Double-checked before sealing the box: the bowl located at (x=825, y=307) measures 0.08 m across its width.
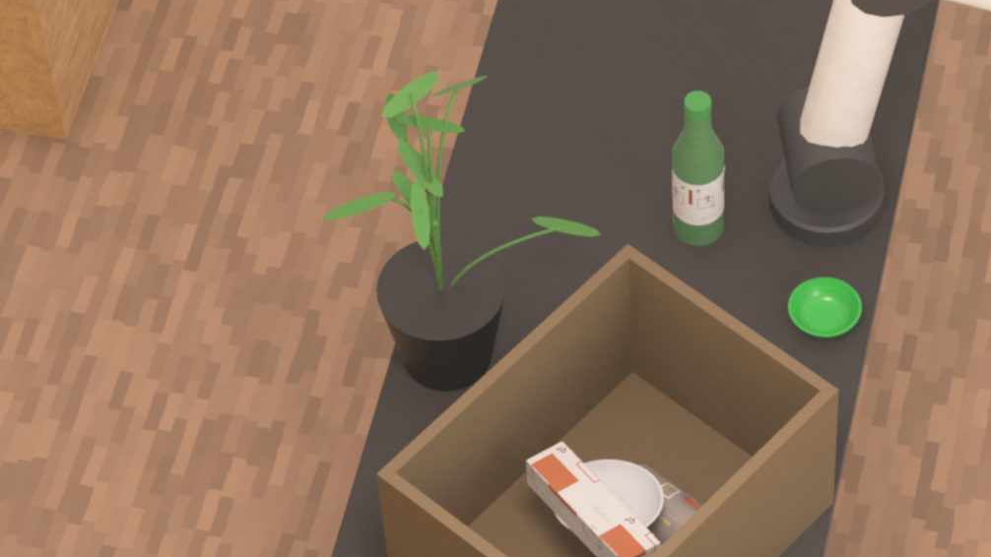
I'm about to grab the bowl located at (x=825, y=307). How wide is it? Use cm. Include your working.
Physical size ≈ 8.0 cm (your figure)
There's nothing to calculate: the width is 8.0 cm.
